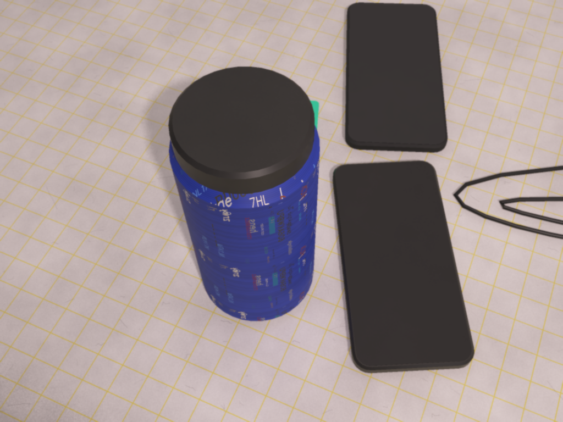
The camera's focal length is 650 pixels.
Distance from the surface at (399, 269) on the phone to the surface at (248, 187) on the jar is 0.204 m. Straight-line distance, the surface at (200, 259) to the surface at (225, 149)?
0.121 m
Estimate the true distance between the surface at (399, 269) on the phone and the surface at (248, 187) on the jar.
No need to estimate: it's 0.204 m.
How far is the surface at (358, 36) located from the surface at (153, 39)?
I get 0.208 m.
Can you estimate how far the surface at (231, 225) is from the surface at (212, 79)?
It comes to 0.084 m.
